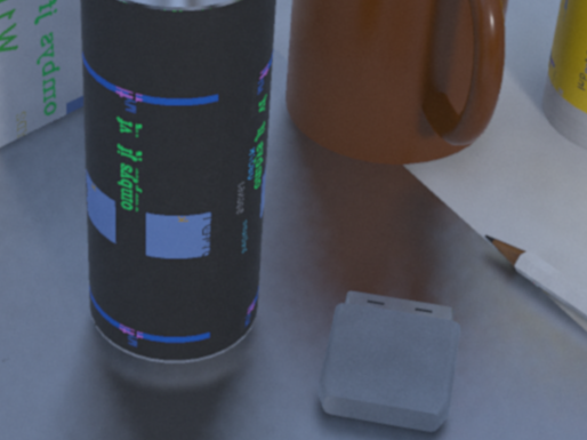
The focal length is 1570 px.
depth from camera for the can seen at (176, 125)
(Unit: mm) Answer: 420mm
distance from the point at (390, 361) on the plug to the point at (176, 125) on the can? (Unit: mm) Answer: 106mm
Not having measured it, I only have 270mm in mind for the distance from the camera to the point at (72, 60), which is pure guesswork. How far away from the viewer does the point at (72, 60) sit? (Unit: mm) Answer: 565mm
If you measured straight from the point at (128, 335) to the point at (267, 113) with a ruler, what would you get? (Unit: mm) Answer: 83mm
